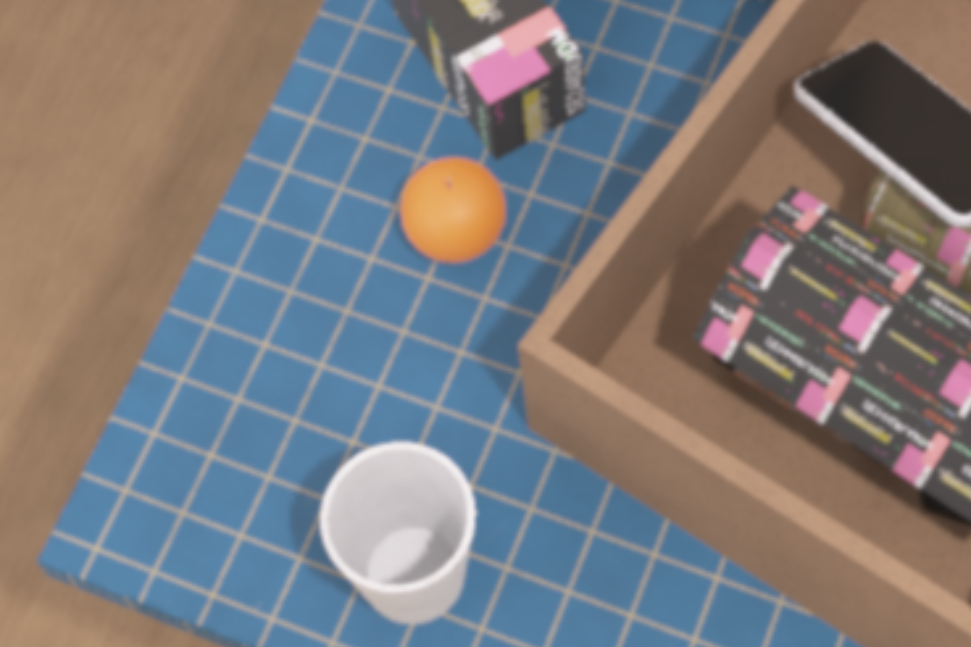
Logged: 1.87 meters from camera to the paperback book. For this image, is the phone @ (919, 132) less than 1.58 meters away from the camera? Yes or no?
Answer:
yes
